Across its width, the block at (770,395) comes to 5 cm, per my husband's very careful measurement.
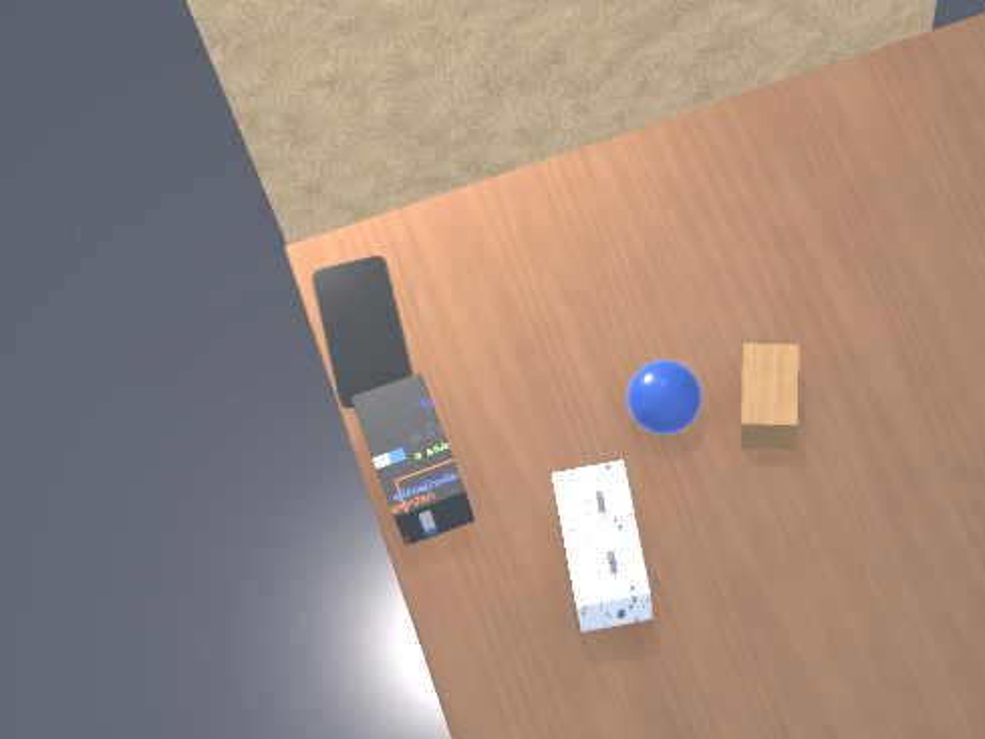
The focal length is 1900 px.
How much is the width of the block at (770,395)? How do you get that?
Actual size ≈ 5.0 cm, as given
So the width is 5.0 cm.
